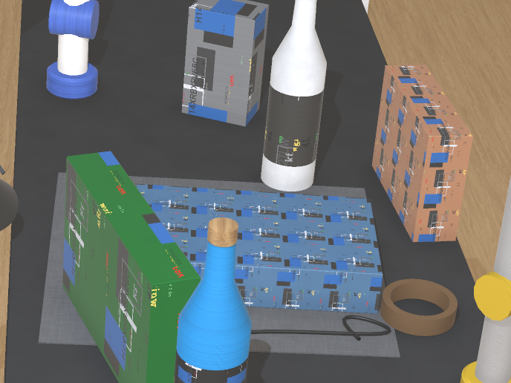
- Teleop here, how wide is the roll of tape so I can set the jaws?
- I'd put it at 0.09 m.
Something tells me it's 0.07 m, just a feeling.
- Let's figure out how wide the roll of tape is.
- Around 0.09 m, I'd say.
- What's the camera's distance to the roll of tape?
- It's roughly 2.05 m from the lens.
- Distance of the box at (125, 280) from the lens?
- Close to 1.84 m.
